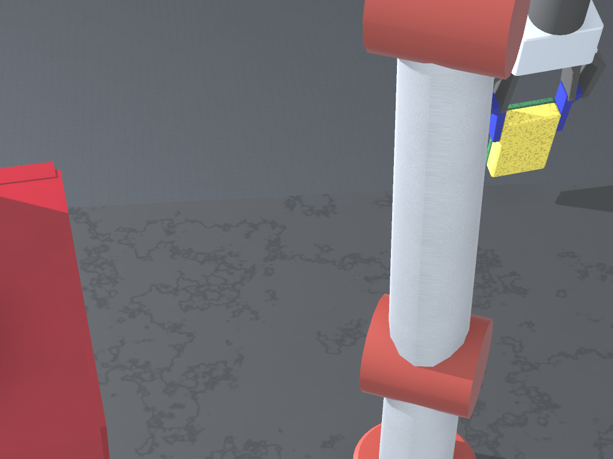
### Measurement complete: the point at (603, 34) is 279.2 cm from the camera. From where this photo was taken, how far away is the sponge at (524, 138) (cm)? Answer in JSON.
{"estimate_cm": 125.4}

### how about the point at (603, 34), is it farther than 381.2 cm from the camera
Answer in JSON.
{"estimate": false}

